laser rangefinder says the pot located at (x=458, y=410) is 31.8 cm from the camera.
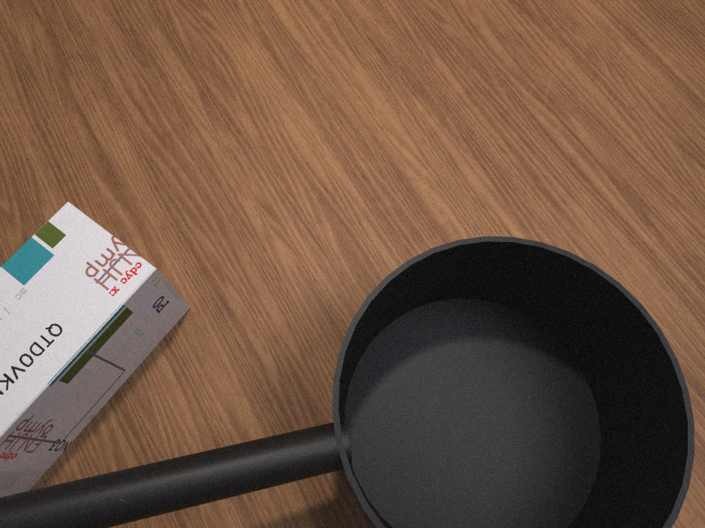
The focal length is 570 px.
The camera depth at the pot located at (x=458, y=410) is 31.8 cm.
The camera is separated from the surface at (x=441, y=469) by 30.7 cm.
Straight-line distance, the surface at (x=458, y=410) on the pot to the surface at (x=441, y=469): 3.3 cm.
